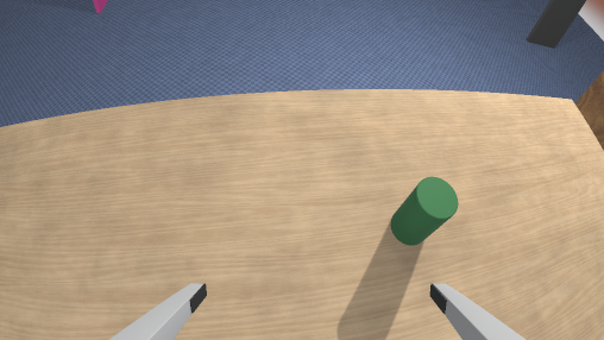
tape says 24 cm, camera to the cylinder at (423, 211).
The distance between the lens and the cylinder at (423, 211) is 24 cm.
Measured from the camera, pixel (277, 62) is 155 cm away.
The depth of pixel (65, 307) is 22 cm.
